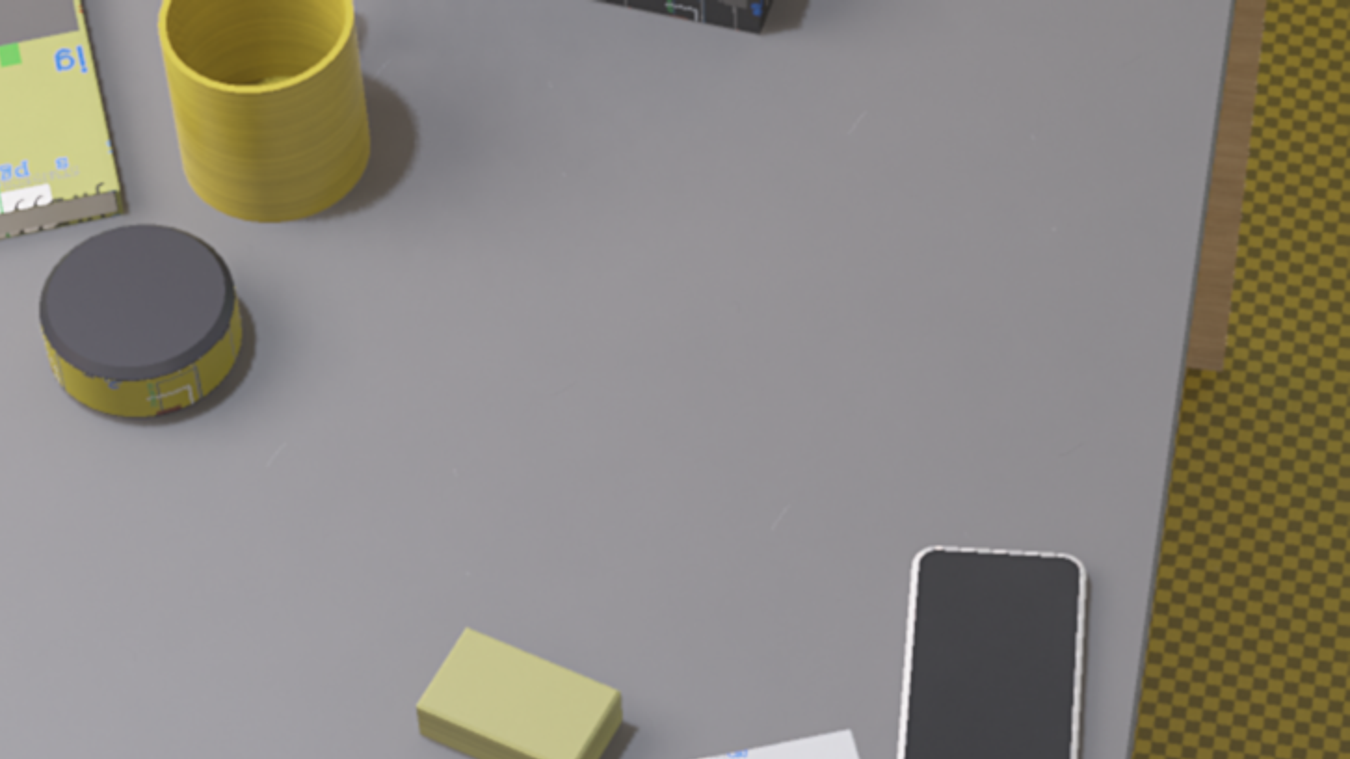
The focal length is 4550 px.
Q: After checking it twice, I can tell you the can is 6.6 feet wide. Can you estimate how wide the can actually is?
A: 6.6 feet can't be right. It looks like about 0.3 feet.
